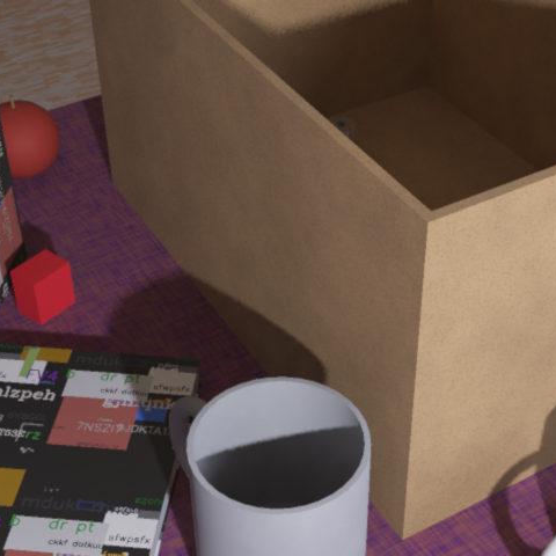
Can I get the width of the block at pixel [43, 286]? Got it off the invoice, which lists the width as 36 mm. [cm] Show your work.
Actual span ≈ 3.6 cm, as given
Answer: 3.6 cm
